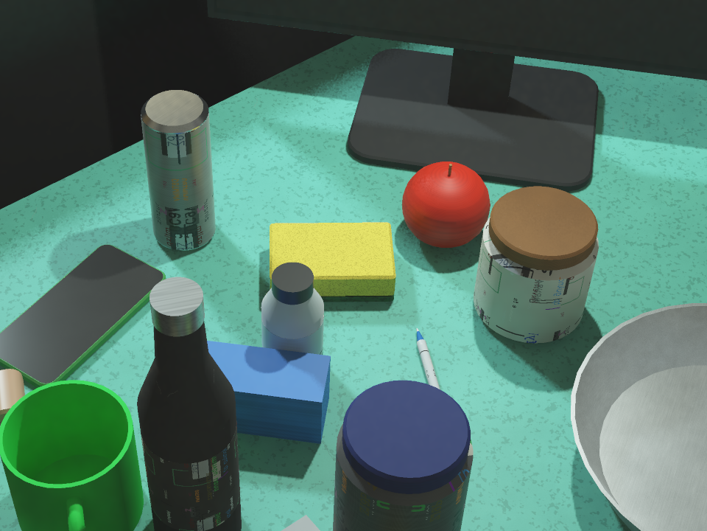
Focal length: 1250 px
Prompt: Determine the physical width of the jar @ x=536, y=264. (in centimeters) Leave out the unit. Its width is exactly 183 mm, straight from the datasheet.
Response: 18.3

